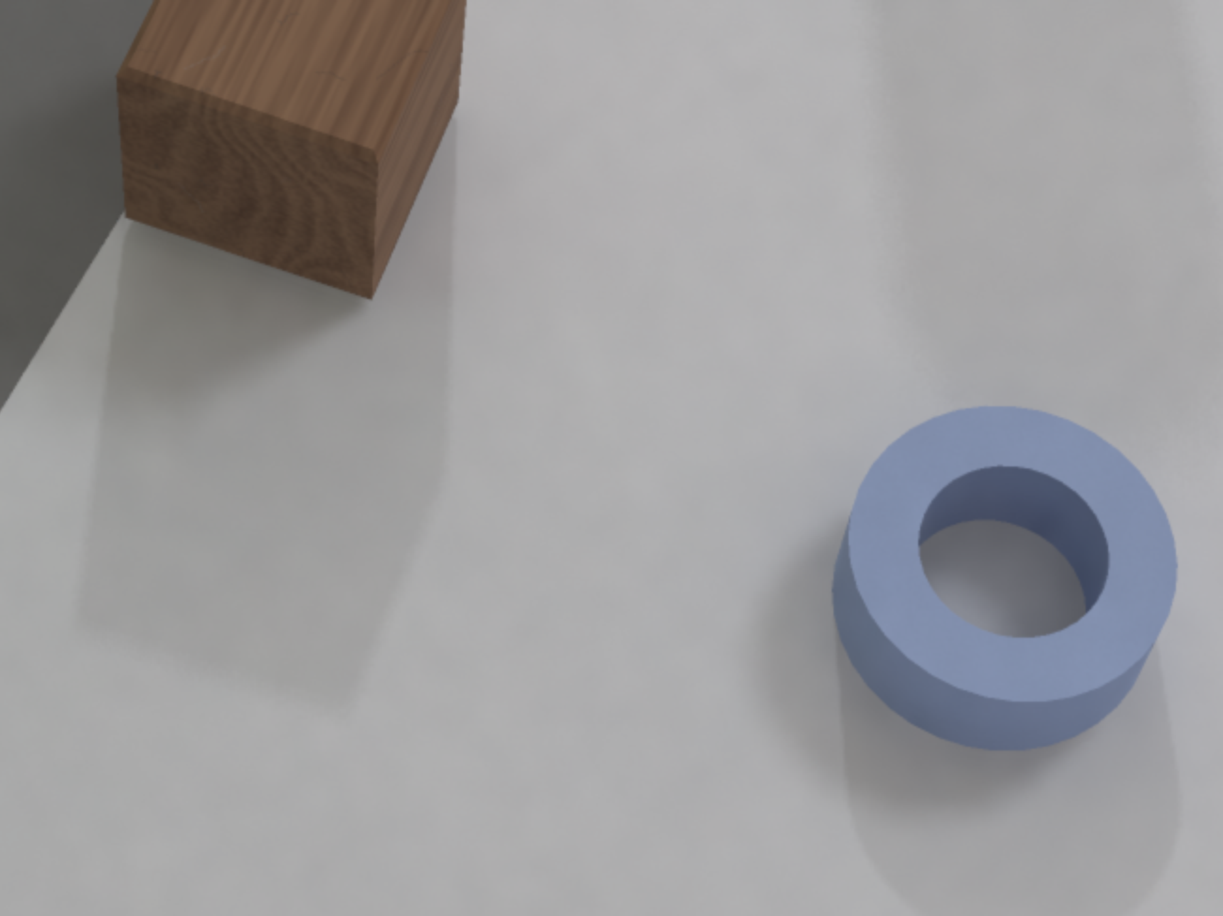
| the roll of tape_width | 54 millimetres |
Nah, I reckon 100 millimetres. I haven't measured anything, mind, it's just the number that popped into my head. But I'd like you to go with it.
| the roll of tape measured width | 54 millimetres |
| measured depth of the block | 555 millimetres |
